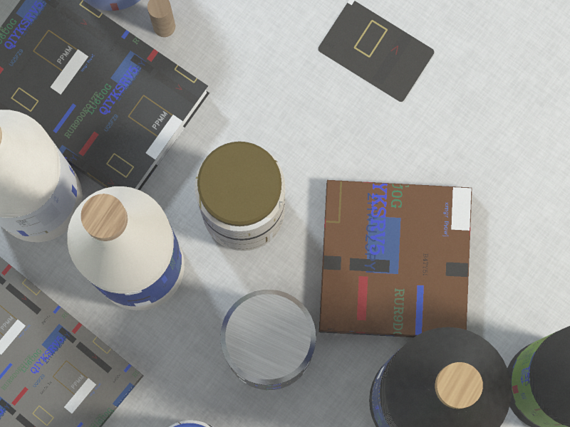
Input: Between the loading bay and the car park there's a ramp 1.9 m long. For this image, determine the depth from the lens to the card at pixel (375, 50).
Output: ~1.5 m.
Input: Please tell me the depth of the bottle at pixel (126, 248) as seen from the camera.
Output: ~1.24 m.
